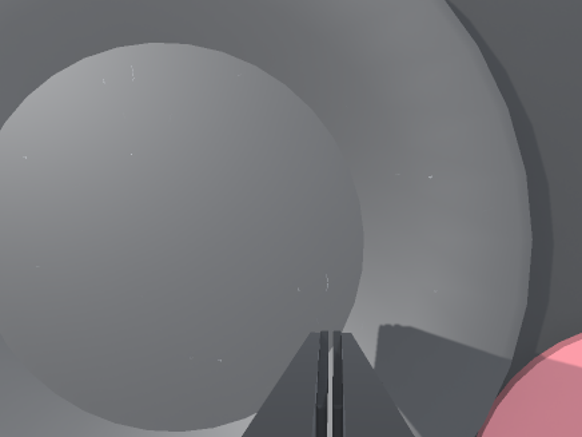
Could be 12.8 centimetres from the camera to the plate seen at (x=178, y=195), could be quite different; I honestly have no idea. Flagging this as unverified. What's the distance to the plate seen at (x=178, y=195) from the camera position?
18.6 centimetres

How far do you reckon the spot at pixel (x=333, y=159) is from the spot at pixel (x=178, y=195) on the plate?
4.6 centimetres

